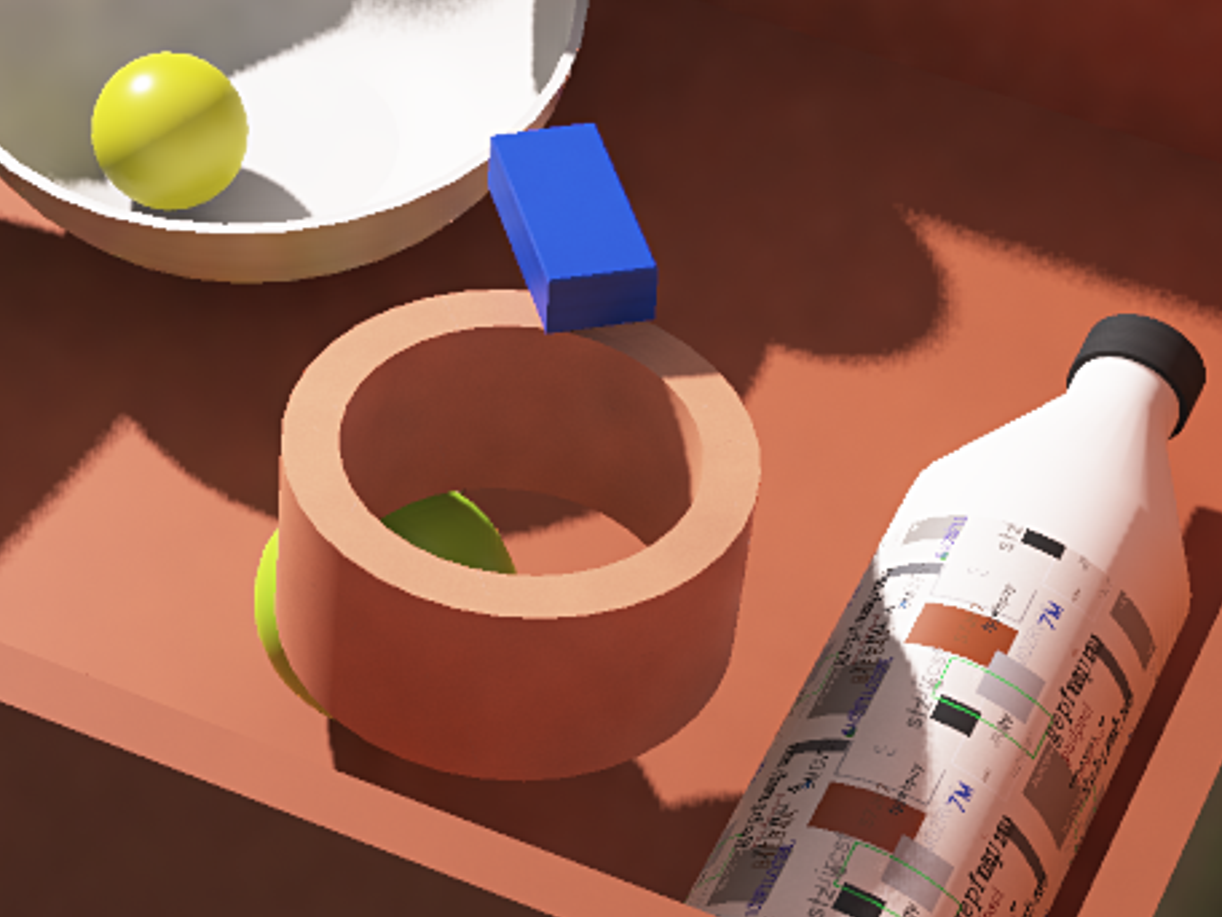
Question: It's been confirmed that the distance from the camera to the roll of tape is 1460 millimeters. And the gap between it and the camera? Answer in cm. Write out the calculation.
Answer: Distance ≈ 146.0 cm (your figure)
No estimate is needed, so the answer is 146.0 cm.
